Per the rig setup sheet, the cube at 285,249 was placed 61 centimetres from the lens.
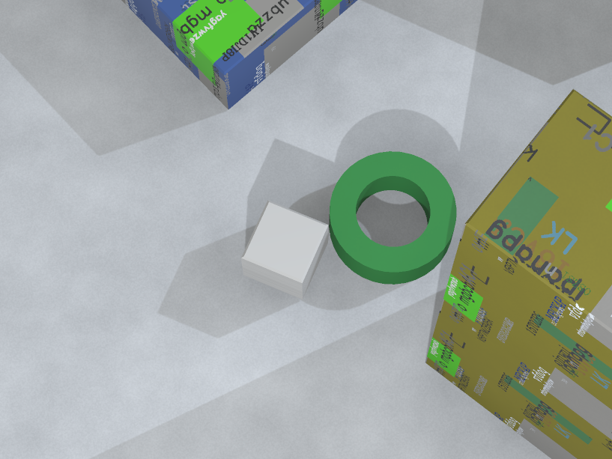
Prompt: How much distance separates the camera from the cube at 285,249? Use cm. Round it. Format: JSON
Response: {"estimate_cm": 61}

